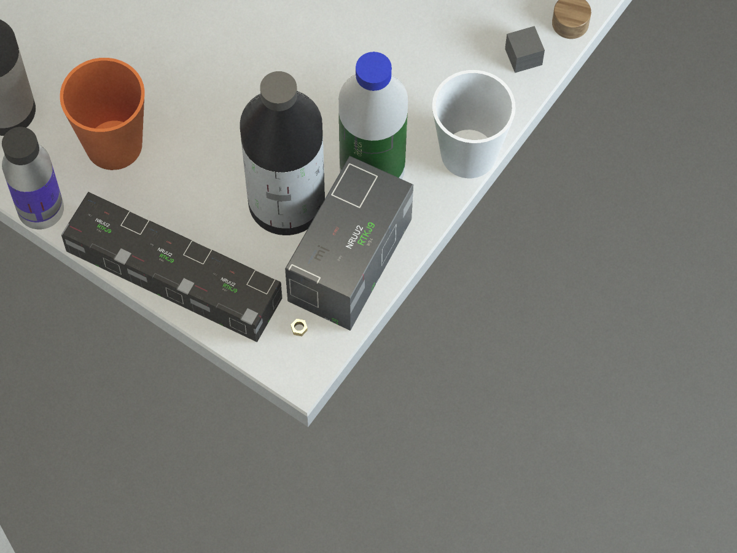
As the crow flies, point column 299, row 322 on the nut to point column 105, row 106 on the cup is 0.3 meters.
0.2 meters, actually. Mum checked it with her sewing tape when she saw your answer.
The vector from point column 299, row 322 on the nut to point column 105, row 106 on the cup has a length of 0.2 meters.
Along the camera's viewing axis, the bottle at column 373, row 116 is 1.3 meters out.
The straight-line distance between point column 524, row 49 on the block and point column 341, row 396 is 0.6 meters.
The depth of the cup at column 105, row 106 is 1.4 meters.
